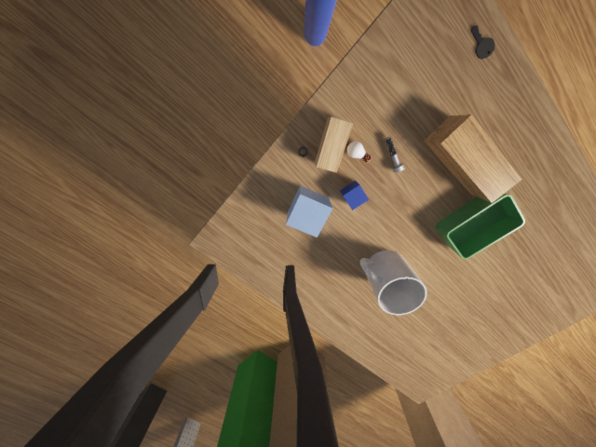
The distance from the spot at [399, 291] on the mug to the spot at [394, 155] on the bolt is 0.27 metres.
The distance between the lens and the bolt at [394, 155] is 0.382 metres.
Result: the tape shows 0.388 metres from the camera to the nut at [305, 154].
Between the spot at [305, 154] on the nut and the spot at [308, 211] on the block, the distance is 0.099 metres.
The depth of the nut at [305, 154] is 0.388 metres.
